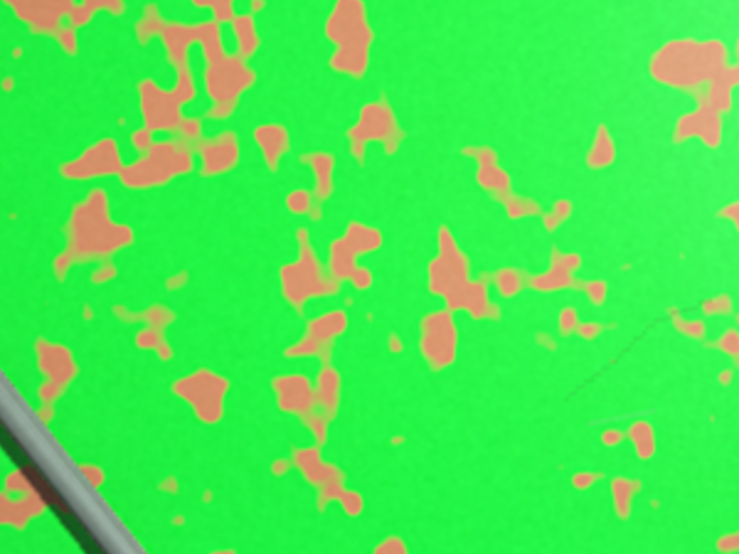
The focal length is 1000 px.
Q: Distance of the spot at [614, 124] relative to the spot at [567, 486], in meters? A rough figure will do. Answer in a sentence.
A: I get 0.06 m.
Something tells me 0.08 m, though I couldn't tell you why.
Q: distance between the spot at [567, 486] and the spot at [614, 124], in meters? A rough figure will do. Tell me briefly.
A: Around 0.06 m, point to point.
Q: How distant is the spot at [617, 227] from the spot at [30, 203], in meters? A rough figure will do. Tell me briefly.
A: Close to 0.09 m.
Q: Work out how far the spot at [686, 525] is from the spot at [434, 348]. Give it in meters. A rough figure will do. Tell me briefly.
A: About 0.05 m.
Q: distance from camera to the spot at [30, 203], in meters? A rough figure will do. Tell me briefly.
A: Roughly 0.17 m from the viewpoint.
